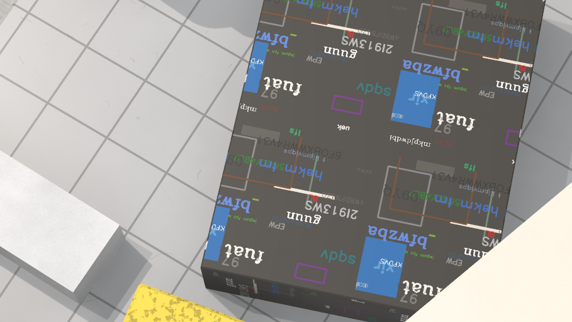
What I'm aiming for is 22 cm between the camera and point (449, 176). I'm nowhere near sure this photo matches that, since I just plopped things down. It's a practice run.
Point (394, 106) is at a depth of 102.4 cm.
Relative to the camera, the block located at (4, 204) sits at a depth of 103.1 cm.
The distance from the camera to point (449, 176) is 101.1 cm.
